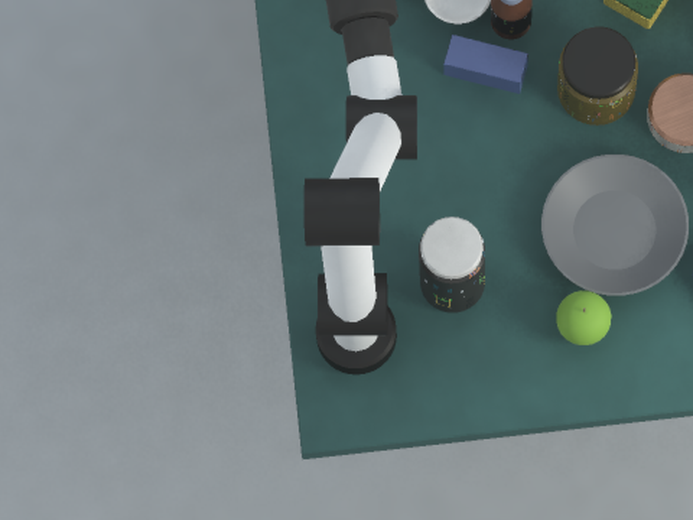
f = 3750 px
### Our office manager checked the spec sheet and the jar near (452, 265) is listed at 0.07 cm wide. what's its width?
Roughly 0.07 metres. The 0.07 cm figure must have the wrong number or unit.

